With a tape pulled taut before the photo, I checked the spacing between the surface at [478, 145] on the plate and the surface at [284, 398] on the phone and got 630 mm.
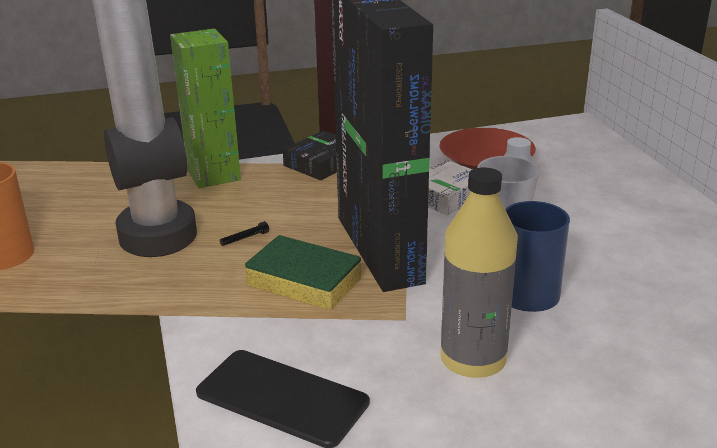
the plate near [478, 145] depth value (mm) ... 1306
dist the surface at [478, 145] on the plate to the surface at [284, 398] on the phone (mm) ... 630
